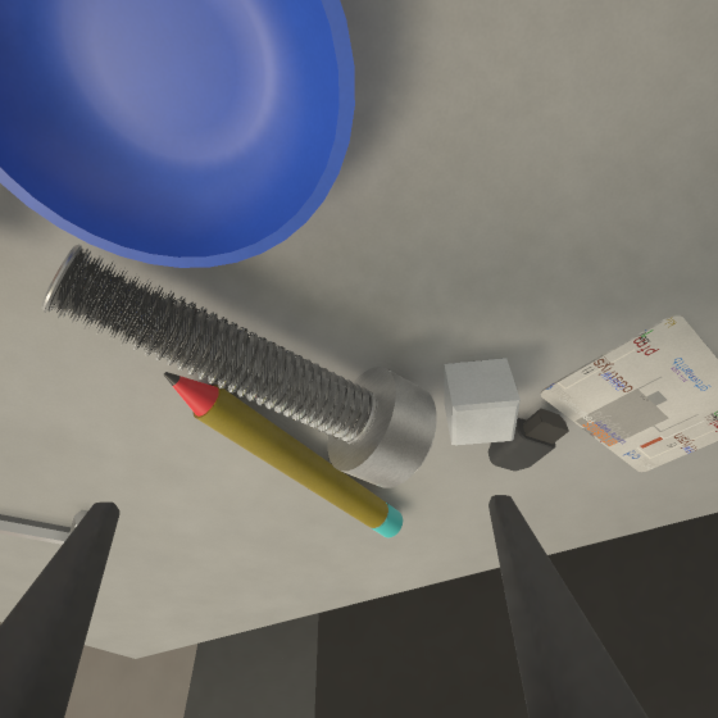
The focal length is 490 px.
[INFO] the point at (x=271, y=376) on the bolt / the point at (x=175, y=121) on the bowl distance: 7 cm
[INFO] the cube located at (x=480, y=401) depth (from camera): 16.2 cm
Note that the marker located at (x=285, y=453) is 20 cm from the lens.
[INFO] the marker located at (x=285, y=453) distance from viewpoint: 20 cm
